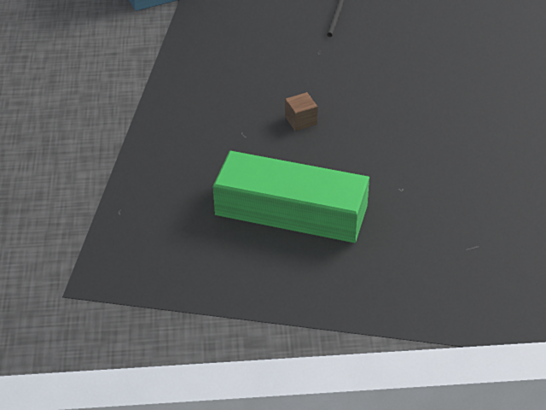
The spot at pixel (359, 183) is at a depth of 81.5 cm.
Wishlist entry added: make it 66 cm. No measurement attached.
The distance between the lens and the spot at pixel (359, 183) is 81.5 cm.
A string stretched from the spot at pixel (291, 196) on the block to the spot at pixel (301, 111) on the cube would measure 11.5 cm.
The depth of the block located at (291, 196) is 80.6 cm.
